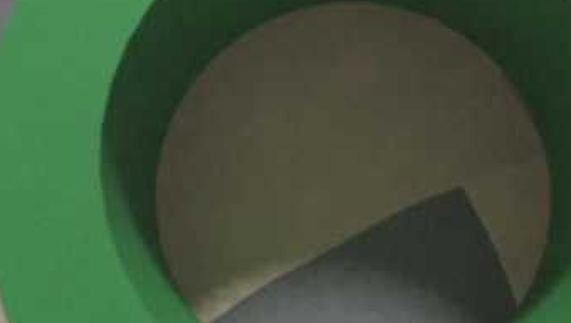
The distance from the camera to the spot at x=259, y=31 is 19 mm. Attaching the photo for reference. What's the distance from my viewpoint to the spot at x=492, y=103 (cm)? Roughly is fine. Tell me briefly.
18 centimeters or so.

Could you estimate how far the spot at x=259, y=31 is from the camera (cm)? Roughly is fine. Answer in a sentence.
19 mm can't be right. It looks like about 19 centimeters.

